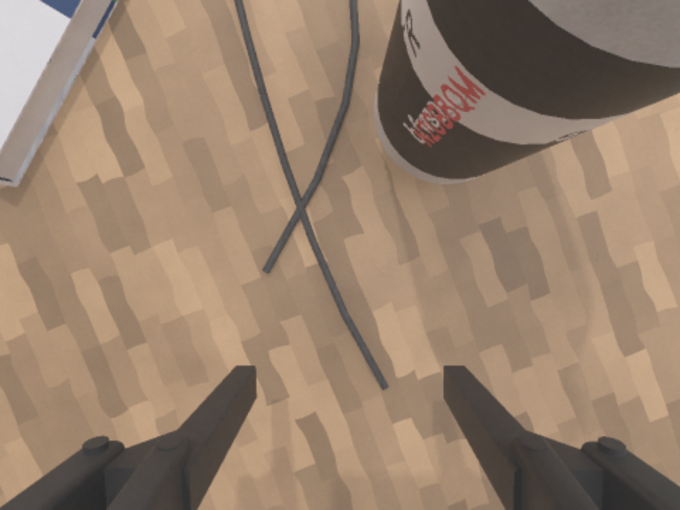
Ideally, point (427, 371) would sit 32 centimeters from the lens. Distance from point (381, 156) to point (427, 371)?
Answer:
The 3D distance between point (427, 371) and point (381, 156) comes to 9.9 centimeters.
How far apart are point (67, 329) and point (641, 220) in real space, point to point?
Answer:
The distance from point (67, 329) to point (641, 220) is 26.1 centimeters.
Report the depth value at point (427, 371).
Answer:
The distance from the camera to point (427, 371) is 17.2 centimeters.
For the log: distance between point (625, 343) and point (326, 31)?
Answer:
In the real scene, point (625, 343) and point (326, 31) are separated by 19.2 centimeters, point to point.
